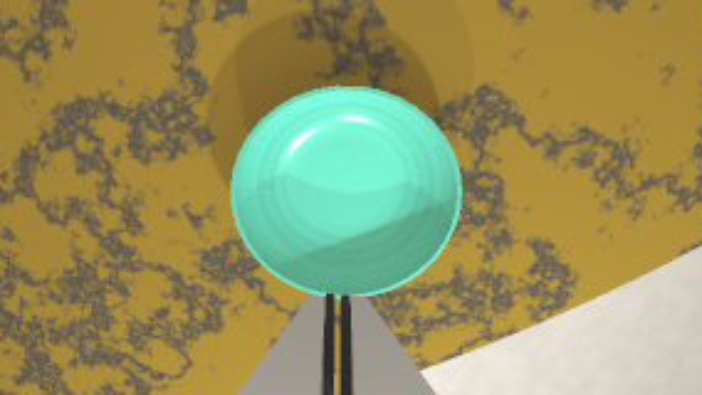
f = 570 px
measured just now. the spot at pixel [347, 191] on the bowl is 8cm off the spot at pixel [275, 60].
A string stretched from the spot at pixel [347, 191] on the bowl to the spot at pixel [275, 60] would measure 8cm.
